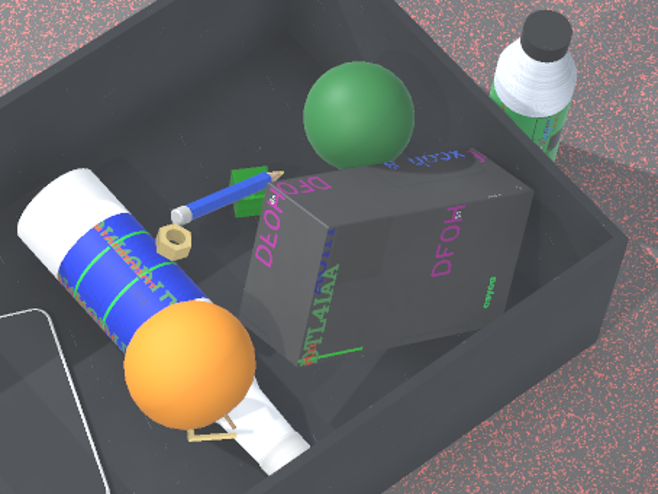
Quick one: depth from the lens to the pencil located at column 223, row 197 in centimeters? 233 cm
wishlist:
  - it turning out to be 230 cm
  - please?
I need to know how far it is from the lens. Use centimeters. 233 cm
